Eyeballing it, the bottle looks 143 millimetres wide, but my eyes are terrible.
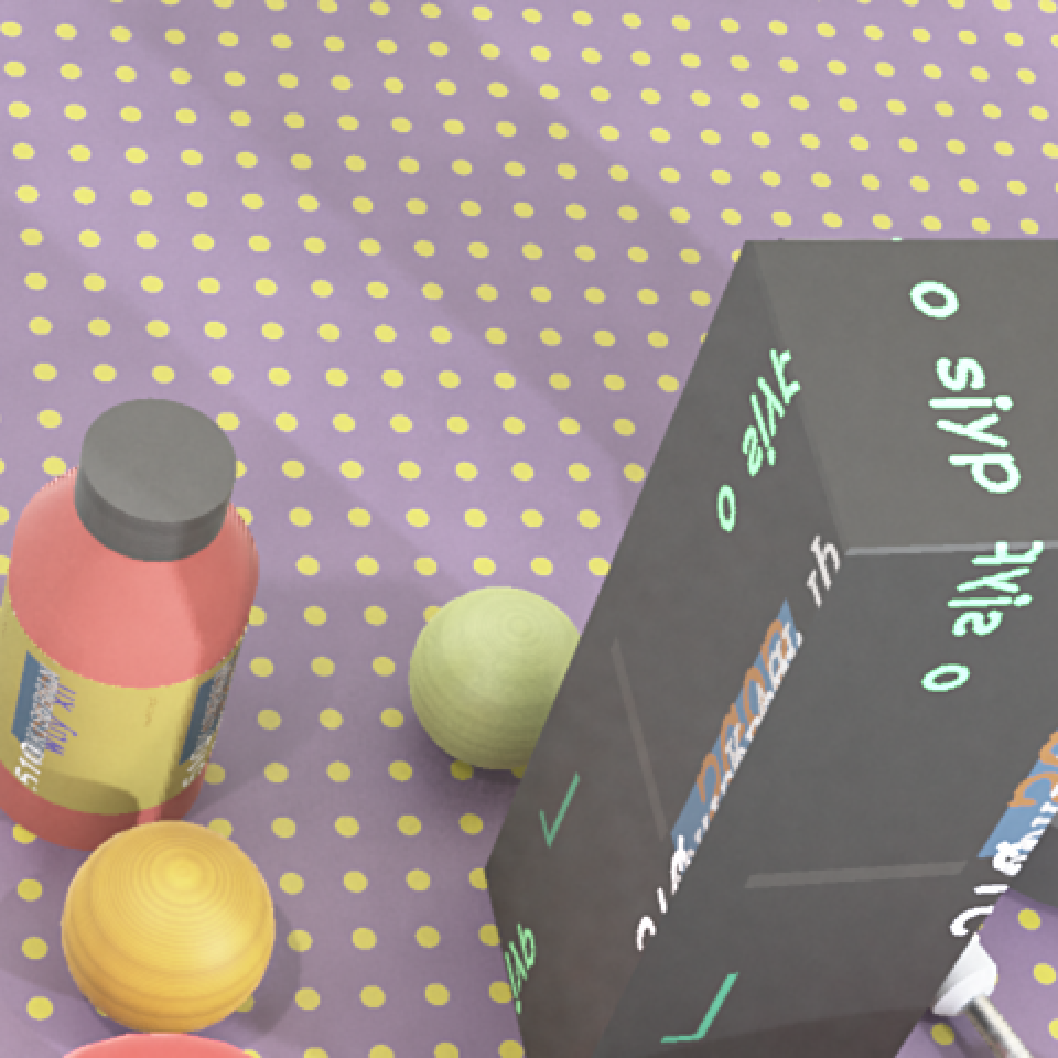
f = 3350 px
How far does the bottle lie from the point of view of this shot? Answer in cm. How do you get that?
Actual size ≈ 4.7 cm
Opposite edges: (4, 601), (239, 648)
Apparent size = √((239 - 4)² + (648 - 601)²) = 240 px
Depth = focal length · actual size / apparent size = 3350 · 4.7 / 240 = 65.6 cm
